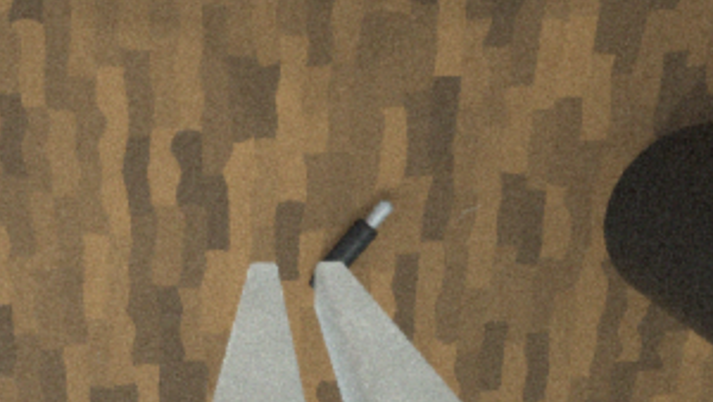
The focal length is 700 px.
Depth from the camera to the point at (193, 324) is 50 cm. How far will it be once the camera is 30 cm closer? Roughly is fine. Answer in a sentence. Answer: Going by the figure you gave, it's 20 cm.
